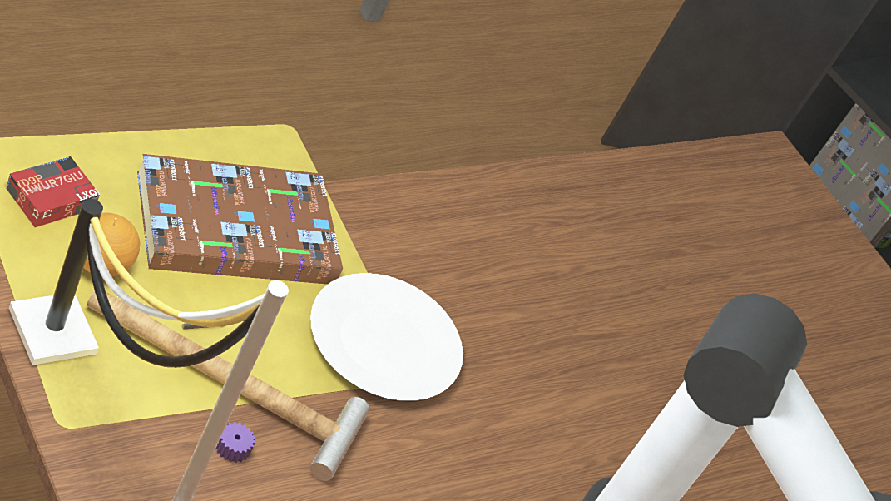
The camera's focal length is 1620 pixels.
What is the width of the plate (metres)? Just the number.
0.19

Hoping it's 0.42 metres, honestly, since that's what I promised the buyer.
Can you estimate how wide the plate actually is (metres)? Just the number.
0.19

